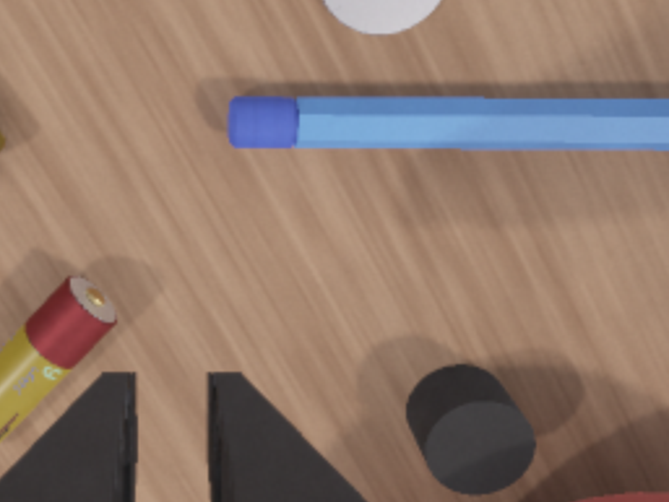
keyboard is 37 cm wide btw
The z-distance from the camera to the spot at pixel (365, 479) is 21 cm.
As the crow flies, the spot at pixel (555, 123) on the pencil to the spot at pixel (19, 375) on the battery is 12 cm.
